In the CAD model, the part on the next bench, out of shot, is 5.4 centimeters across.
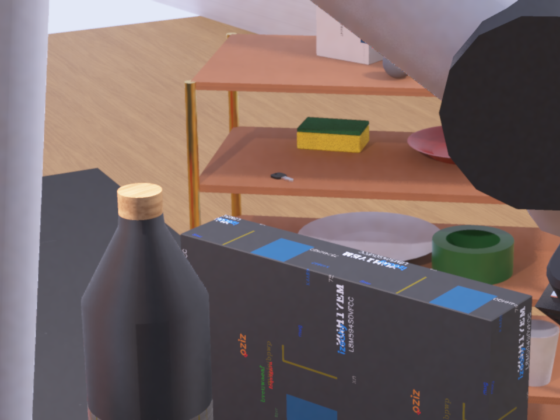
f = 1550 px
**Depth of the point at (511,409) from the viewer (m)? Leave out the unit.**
1.177

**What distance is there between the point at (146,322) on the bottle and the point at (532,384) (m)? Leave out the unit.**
1.227

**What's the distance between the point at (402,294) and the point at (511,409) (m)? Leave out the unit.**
0.121

